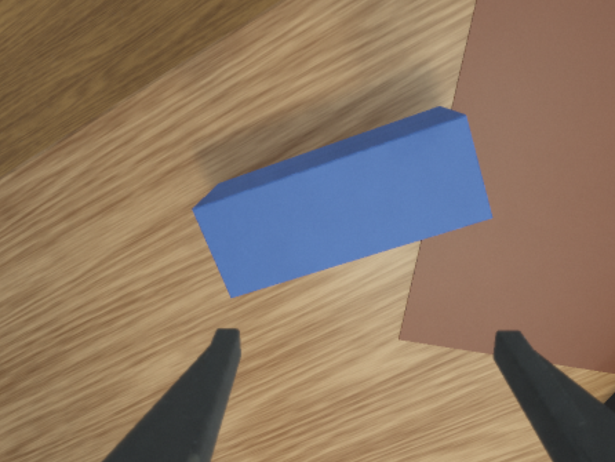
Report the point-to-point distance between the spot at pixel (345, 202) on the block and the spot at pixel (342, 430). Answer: 18.5 cm
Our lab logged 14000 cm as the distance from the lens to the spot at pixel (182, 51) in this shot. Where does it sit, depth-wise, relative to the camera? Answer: Roughly 99.8 cm. The 14000 cm figure must have the wrong number or unit.
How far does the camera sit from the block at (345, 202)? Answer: 21.9 cm
